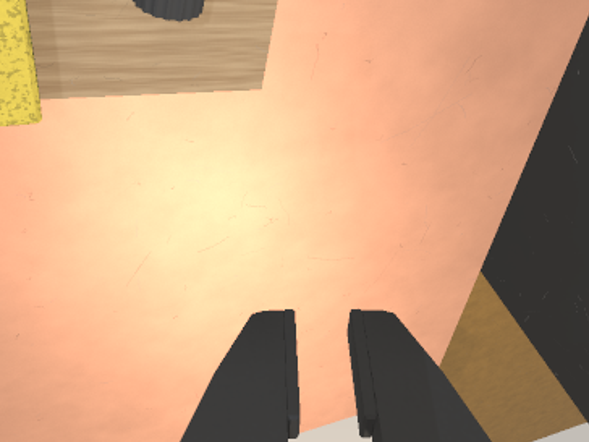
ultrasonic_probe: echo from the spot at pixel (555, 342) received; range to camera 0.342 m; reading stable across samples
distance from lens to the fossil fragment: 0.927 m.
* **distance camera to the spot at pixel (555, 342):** 0.342 m
